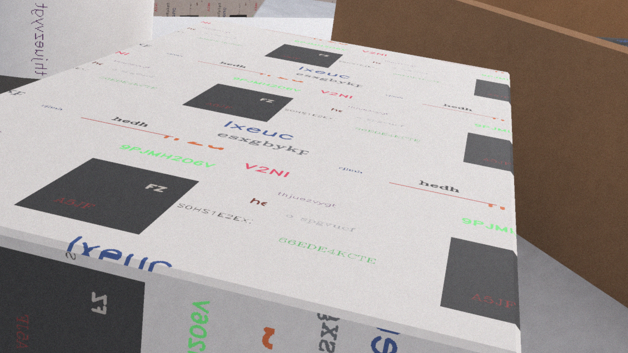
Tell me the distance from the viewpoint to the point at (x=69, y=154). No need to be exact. roughly 13 cm
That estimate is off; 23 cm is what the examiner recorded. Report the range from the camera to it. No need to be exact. 23 cm
